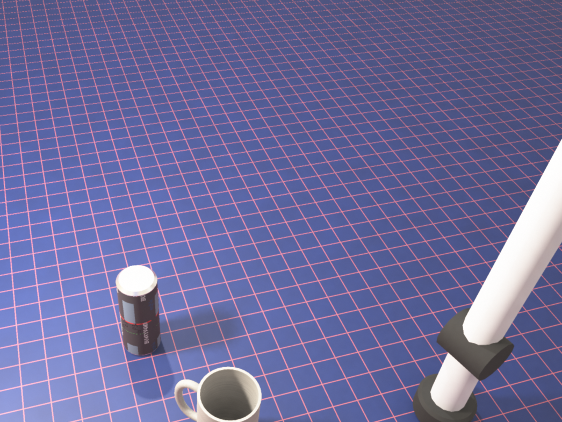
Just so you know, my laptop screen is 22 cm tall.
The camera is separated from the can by 81 cm.
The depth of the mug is 79 cm.
